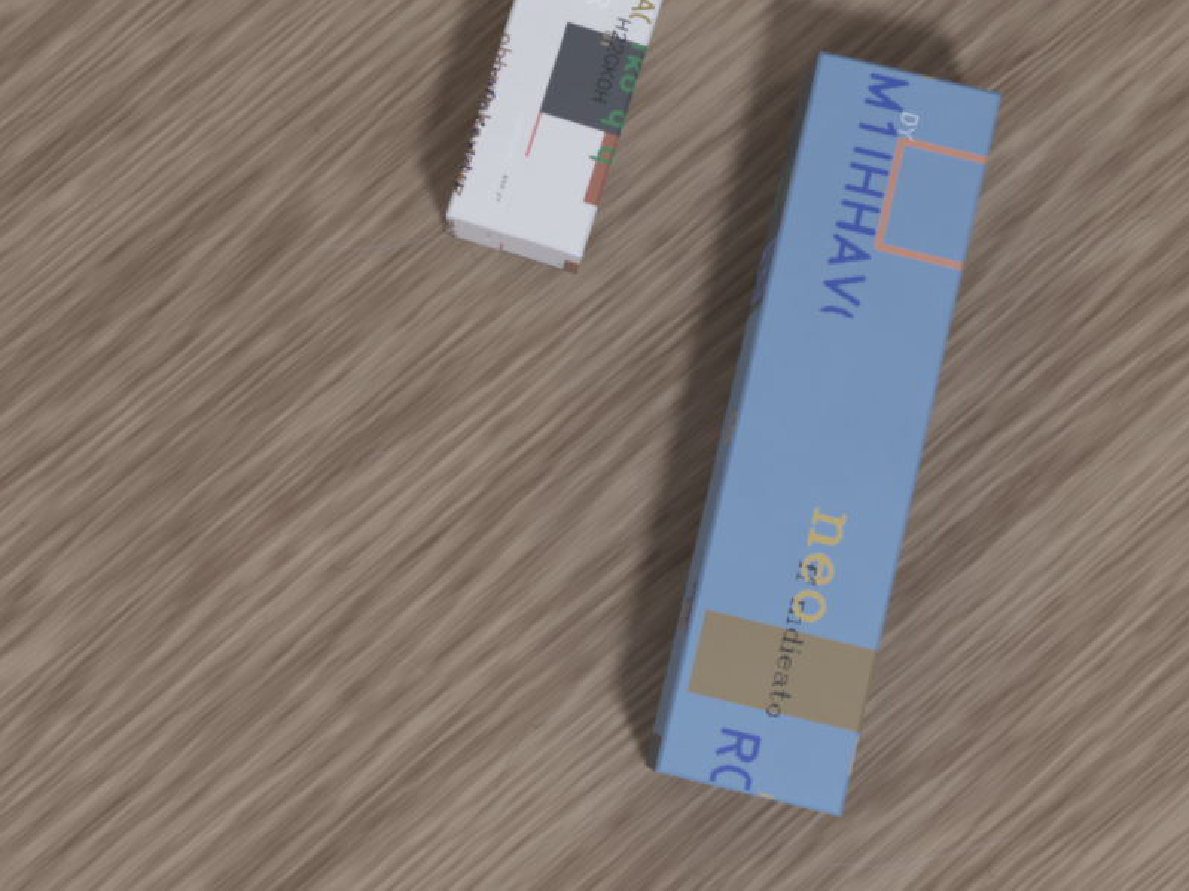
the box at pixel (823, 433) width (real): 5 cm
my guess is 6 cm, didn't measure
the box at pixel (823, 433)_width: 5 cm
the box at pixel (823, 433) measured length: 17 cm
